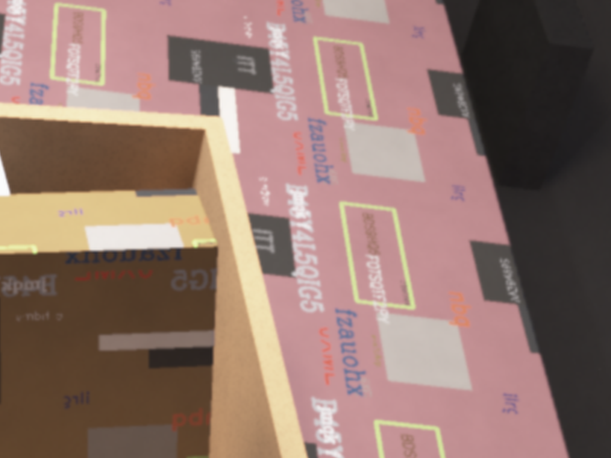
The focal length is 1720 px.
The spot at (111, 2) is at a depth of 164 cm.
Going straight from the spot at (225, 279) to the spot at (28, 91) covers 47 cm.
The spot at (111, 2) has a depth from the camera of 164 cm.
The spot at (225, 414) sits 108 cm from the camera.
